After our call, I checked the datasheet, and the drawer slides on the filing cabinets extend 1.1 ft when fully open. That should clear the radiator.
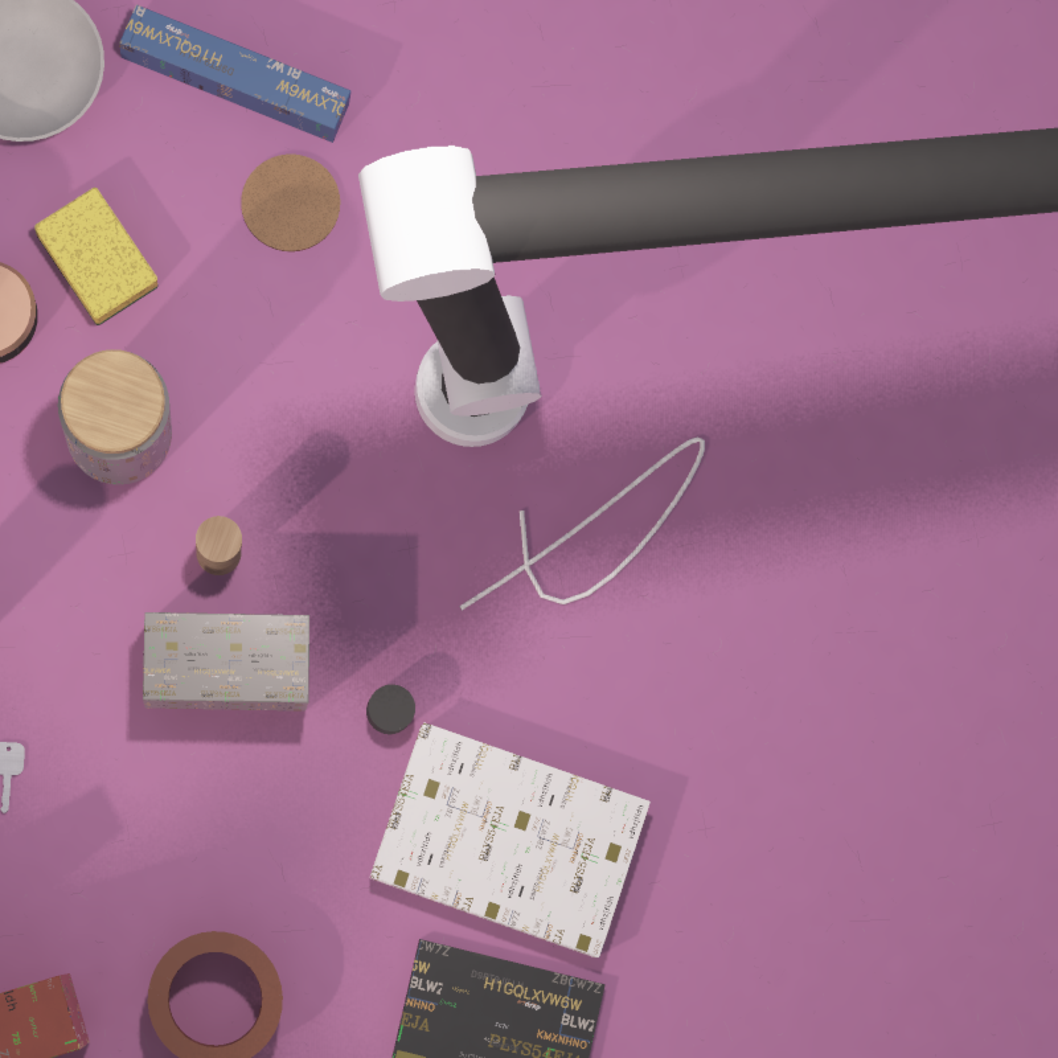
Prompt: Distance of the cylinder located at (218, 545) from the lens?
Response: Roughly 7.6 ft.

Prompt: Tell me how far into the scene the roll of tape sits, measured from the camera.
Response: Approximately 7.5 ft.

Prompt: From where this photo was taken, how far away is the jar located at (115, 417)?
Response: Roughly 7.4 ft from the viewpoint.

